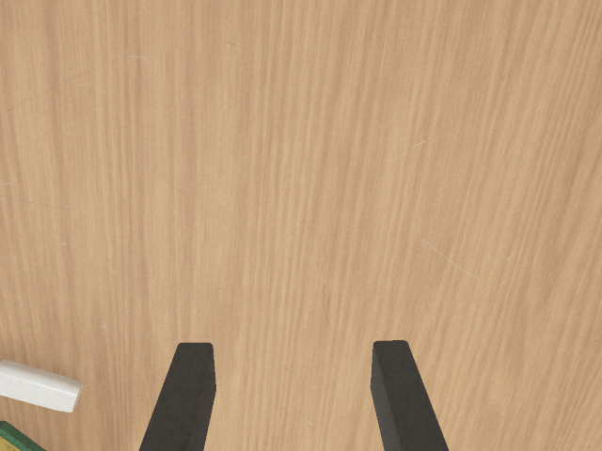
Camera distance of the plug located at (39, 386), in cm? The plug located at (39, 386) has a depth from the camera of 19 cm.
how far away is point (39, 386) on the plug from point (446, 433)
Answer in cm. Going straight from point (39, 386) on the plug to point (446, 433) covers 17.5 cm.
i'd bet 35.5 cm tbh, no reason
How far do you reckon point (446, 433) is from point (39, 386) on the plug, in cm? The segment joining point (39, 386) on the plug and point (446, 433) has a length of 17.5 cm.
